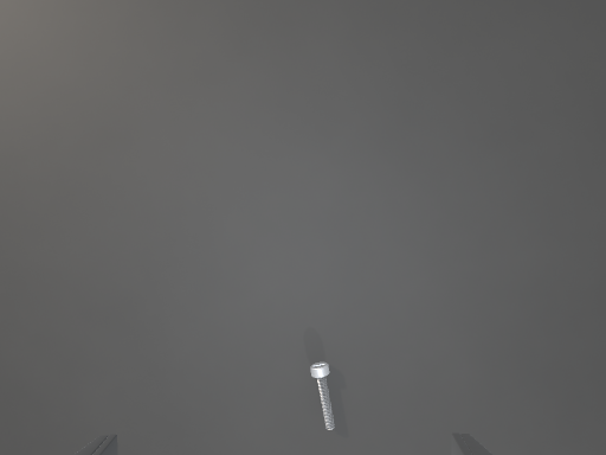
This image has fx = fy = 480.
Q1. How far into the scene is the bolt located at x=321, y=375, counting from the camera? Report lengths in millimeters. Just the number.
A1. 243

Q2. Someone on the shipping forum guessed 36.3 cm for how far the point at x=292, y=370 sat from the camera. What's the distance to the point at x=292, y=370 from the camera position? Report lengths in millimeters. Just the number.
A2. 252

